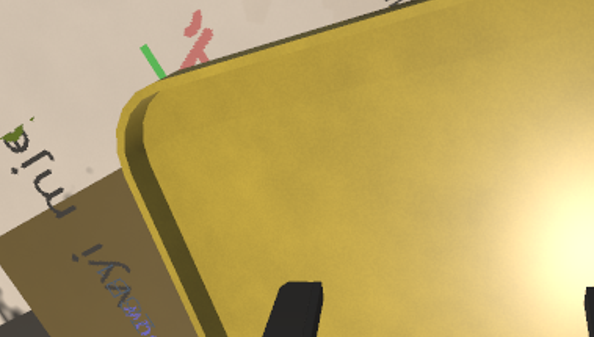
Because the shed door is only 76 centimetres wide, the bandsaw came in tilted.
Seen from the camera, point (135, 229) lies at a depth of 30.2 centimetres.
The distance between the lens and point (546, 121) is 21.4 centimetres.
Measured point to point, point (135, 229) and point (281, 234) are 6 centimetres apart.
